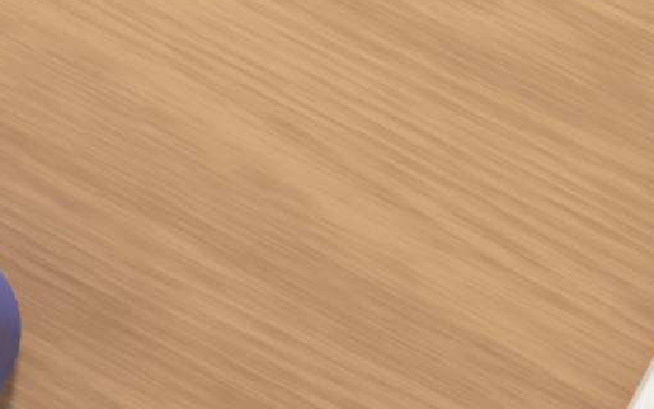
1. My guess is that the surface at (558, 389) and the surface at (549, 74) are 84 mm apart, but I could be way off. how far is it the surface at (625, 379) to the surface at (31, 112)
203 mm
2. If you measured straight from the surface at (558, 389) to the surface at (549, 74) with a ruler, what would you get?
97 mm
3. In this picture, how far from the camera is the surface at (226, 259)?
701 mm
